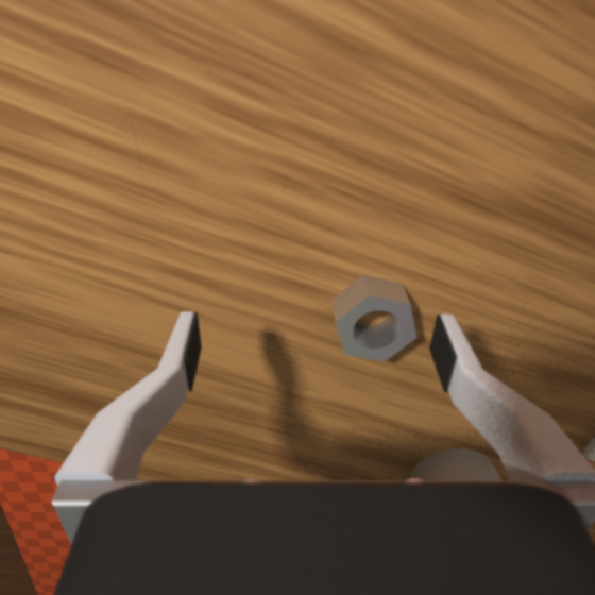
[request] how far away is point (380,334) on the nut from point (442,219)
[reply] 5.8cm
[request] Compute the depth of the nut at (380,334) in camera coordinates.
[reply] 22.6cm
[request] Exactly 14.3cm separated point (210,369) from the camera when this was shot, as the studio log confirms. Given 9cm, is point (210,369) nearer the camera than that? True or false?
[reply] false
